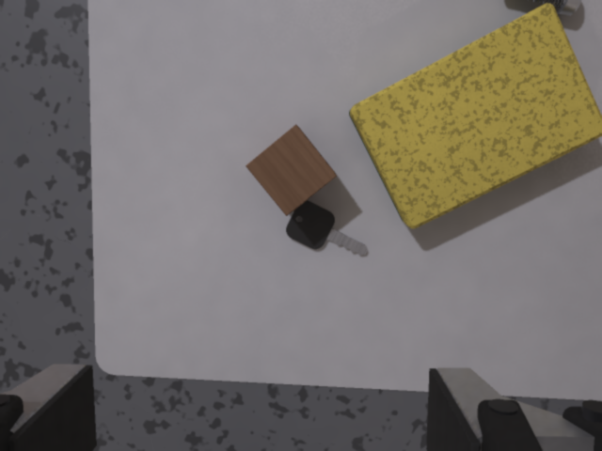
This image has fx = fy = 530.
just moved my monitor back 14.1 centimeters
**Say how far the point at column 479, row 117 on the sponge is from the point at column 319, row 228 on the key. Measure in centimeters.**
About 10.5 centimeters

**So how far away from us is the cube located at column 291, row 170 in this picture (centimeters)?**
About 27 centimeters

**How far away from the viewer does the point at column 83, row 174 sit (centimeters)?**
About 31 centimeters

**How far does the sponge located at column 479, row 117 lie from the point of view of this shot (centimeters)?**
About 27 centimeters

